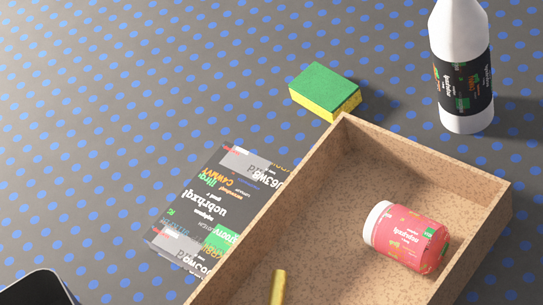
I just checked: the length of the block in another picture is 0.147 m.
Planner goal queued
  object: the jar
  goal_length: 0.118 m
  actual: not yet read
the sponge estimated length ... 0.099 m
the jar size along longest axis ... 0.108 m
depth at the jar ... 1.187 m
